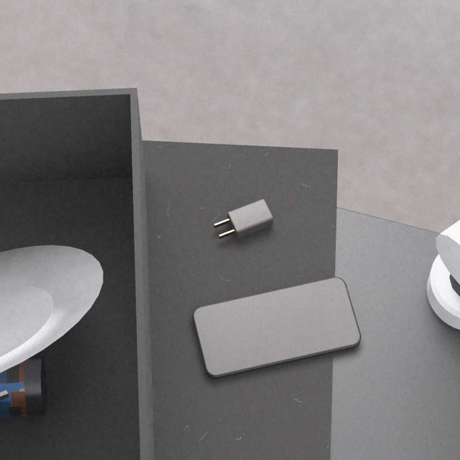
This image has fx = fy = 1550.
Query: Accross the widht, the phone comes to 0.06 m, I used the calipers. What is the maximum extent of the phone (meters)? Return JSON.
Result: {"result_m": 0.12}
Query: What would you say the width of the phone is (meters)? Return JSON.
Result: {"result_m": 0.06}
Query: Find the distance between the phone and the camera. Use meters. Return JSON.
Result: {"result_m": 1.19}
